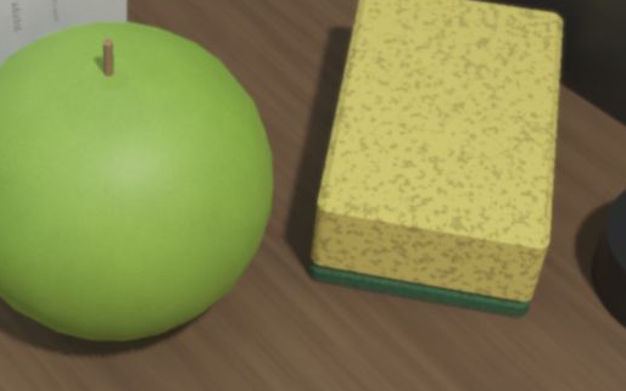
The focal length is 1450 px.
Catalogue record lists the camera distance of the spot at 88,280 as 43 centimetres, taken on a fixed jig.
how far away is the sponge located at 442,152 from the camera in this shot 50 centimetres.
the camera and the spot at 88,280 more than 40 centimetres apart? Yes.
